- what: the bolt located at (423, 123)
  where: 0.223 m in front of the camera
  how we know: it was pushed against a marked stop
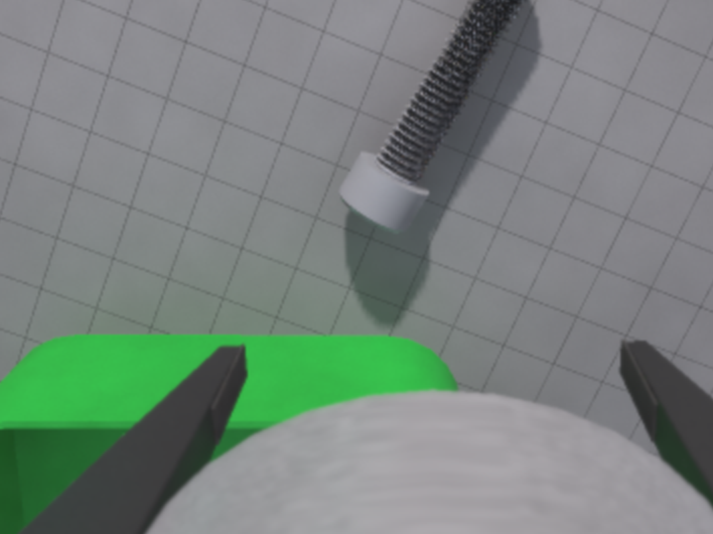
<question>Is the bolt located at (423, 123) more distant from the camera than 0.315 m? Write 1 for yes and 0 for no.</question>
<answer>0</answer>
